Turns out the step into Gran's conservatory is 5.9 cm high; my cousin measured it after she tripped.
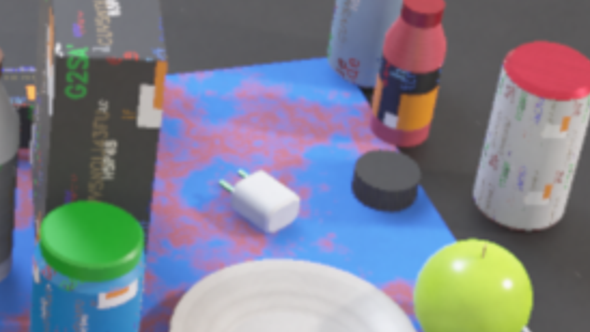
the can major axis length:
13 cm.
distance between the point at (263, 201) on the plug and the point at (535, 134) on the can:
19 cm.
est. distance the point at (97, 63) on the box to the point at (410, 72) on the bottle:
34 cm.
